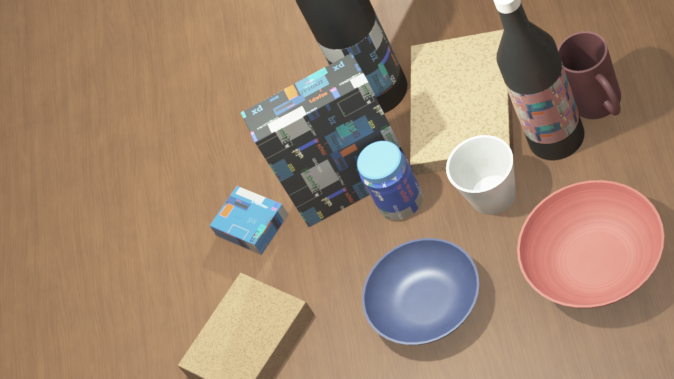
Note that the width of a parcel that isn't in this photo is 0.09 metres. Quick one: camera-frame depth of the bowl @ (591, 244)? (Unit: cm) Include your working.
Real span ≈ 18.0 cm
Opposite edges: (517, 244), (663, 244)
Apparent span = 663 - 517 = 146 px
Focal length ≈ 1580 px
Distance = focal length · real span / apparent span = 1580 · 18.0 / 146 = 194.8 cm
